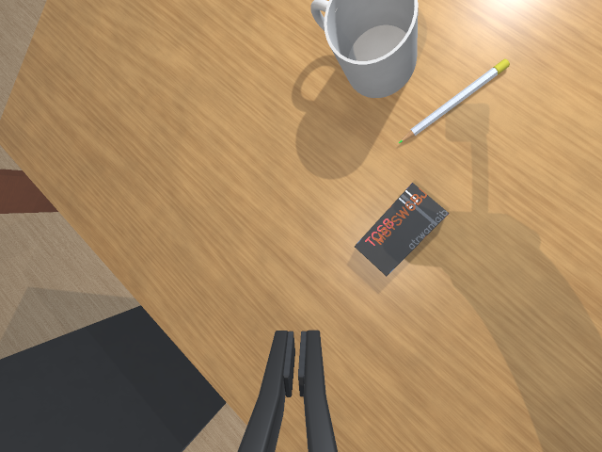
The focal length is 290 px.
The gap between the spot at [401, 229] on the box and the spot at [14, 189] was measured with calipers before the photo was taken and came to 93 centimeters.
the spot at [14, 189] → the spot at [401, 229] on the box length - 93 centimeters
